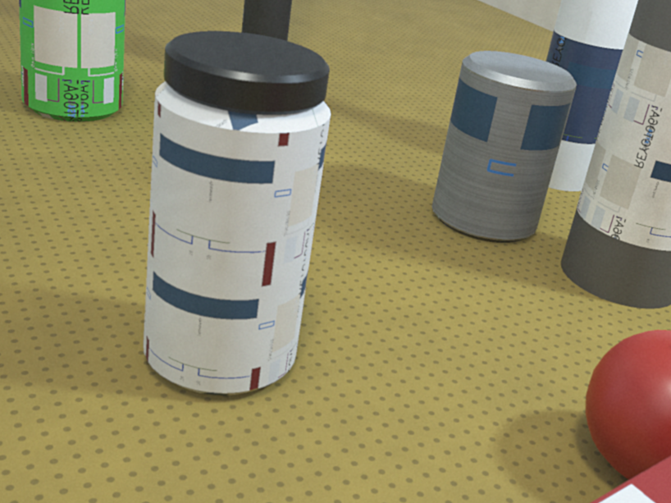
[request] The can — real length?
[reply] 12.2 cm
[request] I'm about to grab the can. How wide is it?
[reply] 7.1 cm
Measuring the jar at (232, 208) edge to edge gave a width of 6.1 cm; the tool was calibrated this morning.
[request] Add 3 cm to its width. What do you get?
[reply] 9.1 cm
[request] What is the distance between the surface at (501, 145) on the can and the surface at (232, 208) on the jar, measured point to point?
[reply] 22.5 cm
